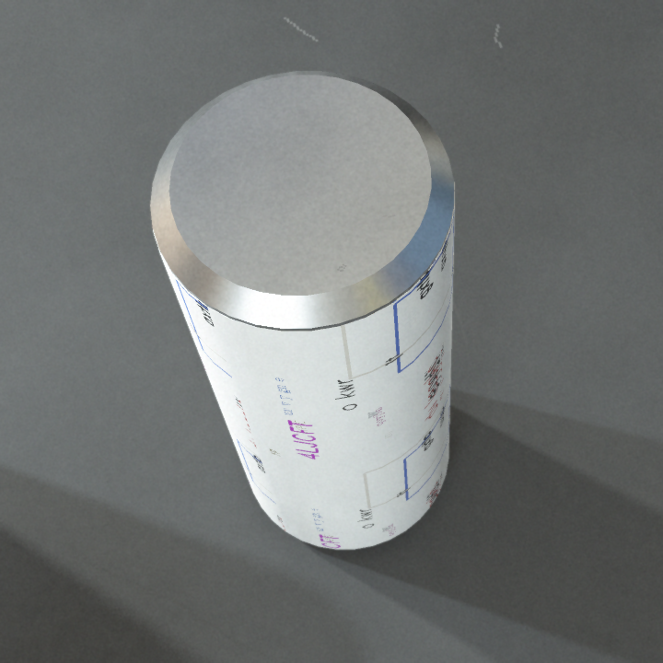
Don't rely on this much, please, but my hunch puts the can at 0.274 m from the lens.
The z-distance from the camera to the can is 0.208 m.
